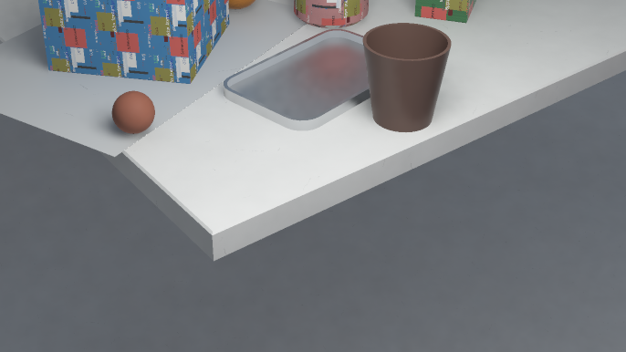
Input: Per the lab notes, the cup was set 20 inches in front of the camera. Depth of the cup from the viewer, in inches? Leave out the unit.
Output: 20
